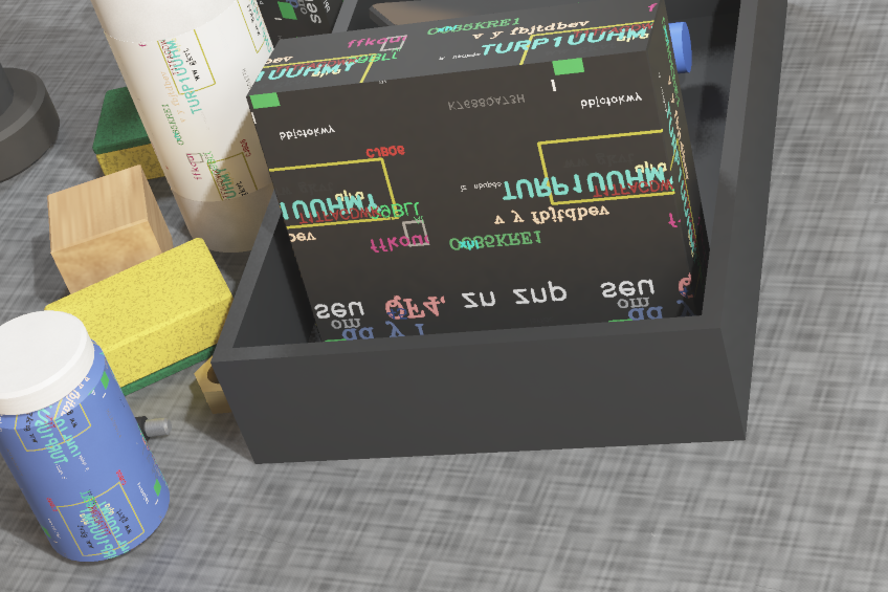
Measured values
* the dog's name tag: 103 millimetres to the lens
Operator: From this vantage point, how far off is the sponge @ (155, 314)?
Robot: Its depth is about 1151 millimetres.
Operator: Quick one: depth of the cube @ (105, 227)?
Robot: Approximately 1186 millimetres.
